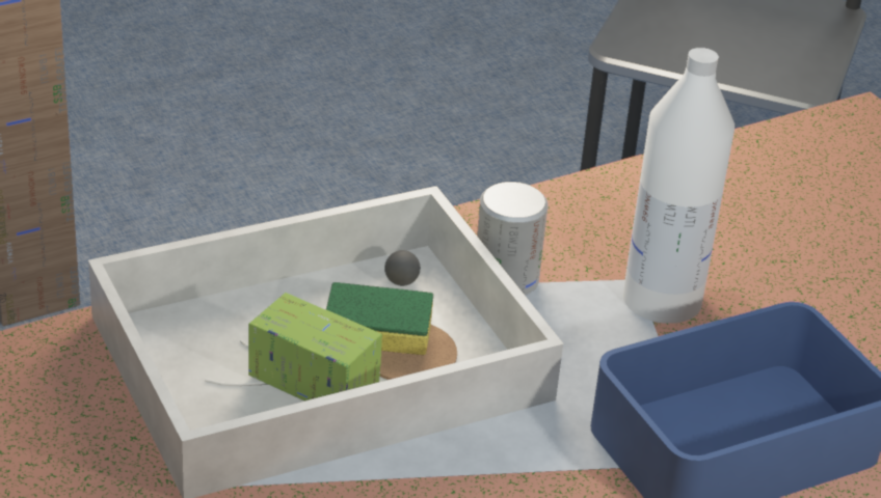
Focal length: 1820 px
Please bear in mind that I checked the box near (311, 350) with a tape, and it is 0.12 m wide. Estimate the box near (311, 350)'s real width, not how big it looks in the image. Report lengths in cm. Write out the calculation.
Physical size ≈ 12.0 cm (your figure)
So the width is 12.0 cm.
